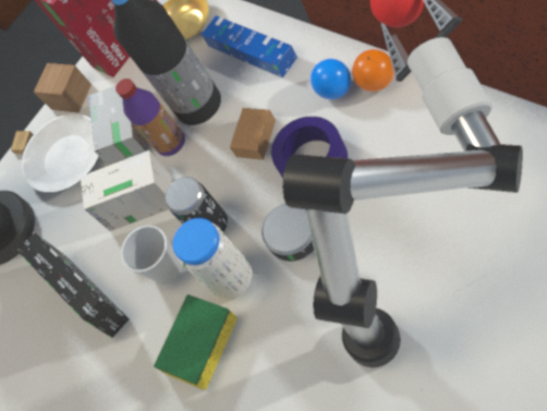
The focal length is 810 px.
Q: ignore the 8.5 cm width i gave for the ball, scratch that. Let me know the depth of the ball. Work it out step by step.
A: True size ≈ 6.2 cm
Endpoints: (311, 79), (350, 79)
Size in pixels = 350 - 311 = 39 px
Depth = focal length * true size / size in pixels = 810 * 6.2 / 39 = 128.8 cm
